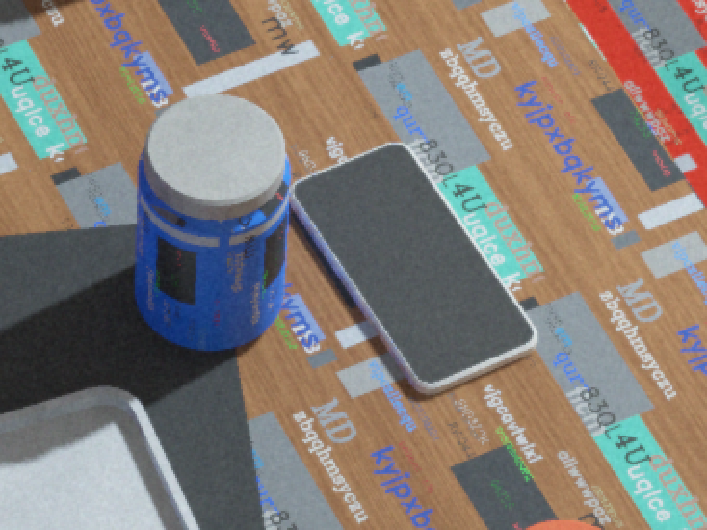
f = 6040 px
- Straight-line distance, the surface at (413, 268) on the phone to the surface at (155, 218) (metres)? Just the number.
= 0.16
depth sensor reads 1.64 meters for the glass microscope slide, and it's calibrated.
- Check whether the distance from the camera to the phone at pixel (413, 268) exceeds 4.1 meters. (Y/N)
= N
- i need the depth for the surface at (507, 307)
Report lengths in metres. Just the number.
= 2.99
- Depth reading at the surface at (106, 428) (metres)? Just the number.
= 2.94
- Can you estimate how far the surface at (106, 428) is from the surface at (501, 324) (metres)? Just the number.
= 0.2
